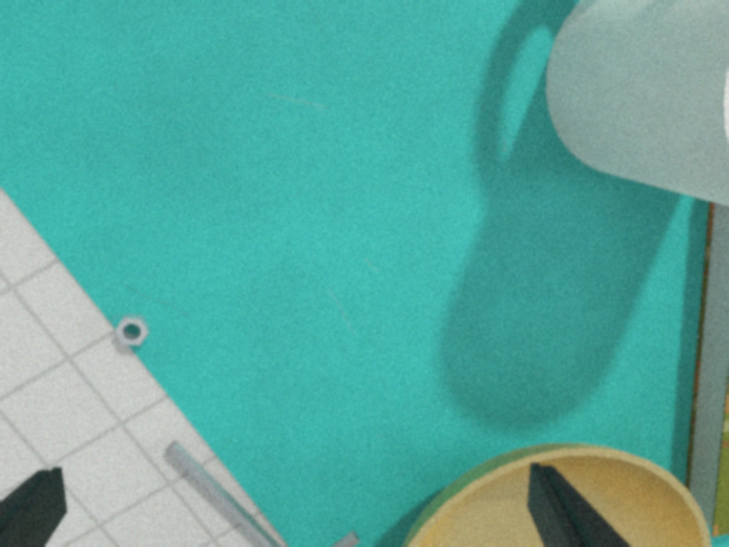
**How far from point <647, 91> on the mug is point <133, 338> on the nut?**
183 millimeters

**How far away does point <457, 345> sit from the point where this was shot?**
268 millimeters

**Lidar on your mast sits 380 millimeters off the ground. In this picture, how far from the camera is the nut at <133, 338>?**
241 millimeters

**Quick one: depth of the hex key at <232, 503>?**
265 millimeters

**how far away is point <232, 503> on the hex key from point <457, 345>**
107 millimeters

